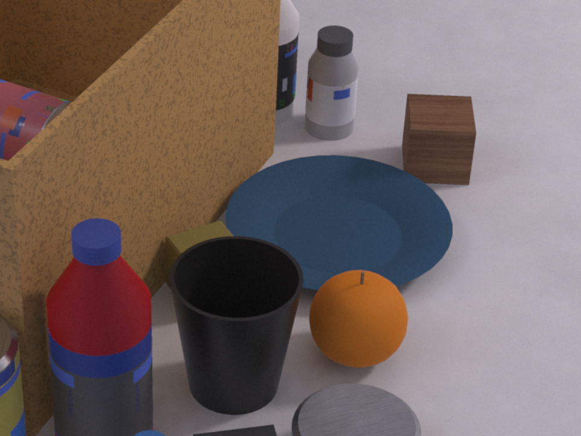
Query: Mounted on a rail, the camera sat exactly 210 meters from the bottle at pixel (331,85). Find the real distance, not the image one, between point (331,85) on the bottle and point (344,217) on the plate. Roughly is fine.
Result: About 0.13 meters
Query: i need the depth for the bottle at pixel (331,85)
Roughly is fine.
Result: It looks closer to 1.3 meters, so I'd double-check that 210 meters.
